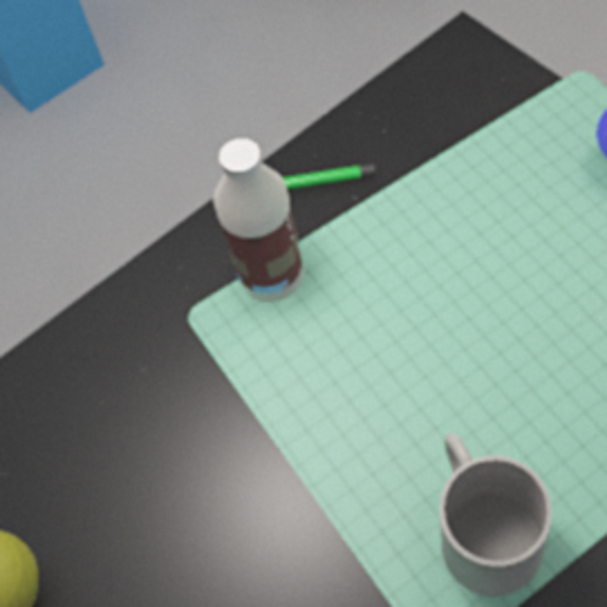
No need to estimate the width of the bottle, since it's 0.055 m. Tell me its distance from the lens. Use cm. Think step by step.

Real size ≈ 5.5 cm (from the question)
Endpoints: (221, 229), (289, 212)
Apparent size = √((289 − 221)² + (229 − 212)²) = 70 px
Focal length ≈ 1070 px
Distance = focal length × real size / apparent size = 1070 × 5.5 / 70 = 84.1 cm
